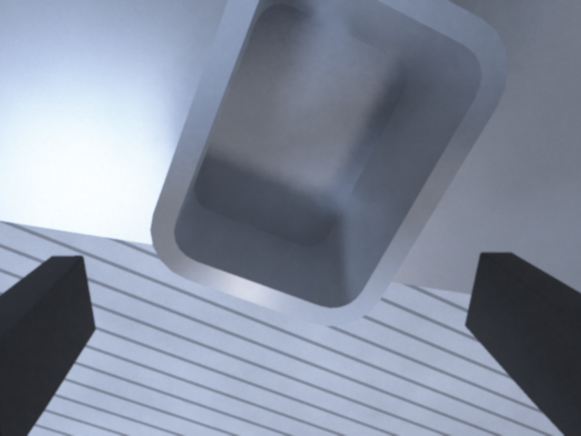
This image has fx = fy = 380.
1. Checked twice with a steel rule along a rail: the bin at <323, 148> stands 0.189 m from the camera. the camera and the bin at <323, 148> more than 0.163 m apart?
Yep
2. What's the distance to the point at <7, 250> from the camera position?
0.192 m.
